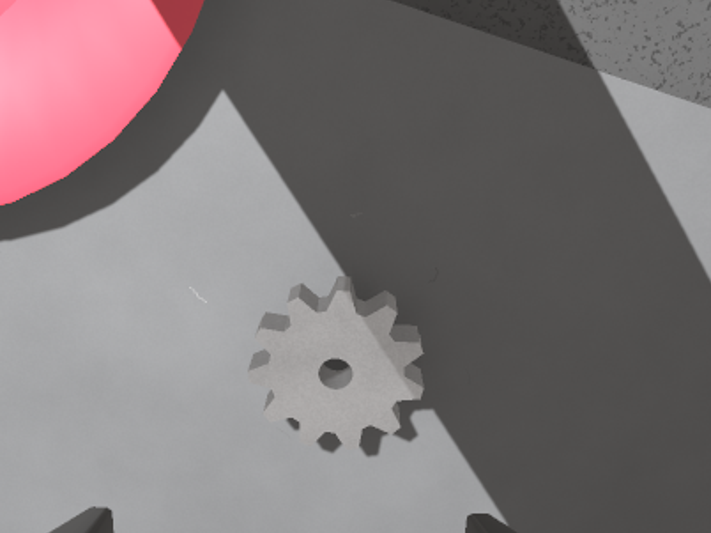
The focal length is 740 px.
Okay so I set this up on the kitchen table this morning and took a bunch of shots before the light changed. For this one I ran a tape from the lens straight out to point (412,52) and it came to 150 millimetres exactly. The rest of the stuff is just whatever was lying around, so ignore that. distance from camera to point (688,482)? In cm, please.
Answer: 18
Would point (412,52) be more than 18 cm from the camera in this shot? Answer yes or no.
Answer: no
